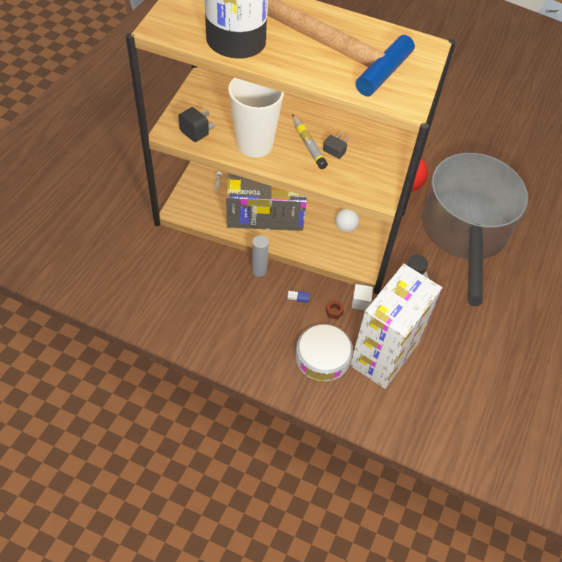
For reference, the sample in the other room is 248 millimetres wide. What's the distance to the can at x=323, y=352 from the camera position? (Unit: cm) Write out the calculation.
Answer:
Real span ≈ 8.4 cm
Edge pixels: (296, 352), (352, 352)
Span in the image = 352 − 296 = 56 px
Focal length ≈ 710 px
Distance from the camera = focal length × real span ÷ span in the image = 710 × 8.4 ÷ 56 = 106.5 cm
